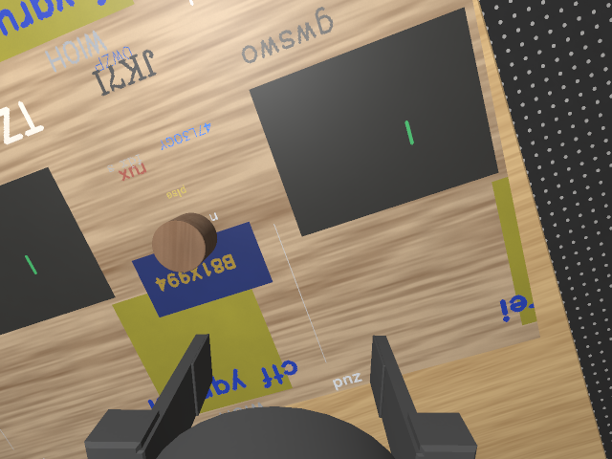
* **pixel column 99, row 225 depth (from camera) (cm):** 25
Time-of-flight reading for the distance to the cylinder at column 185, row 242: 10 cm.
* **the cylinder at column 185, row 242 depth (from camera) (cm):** 10
